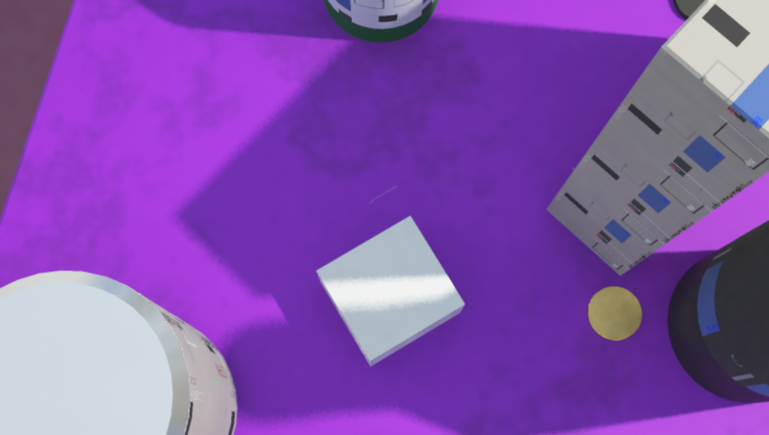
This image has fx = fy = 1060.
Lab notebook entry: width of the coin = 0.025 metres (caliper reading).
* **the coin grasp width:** 0.025 metres.
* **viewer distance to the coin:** 0.494 metres.
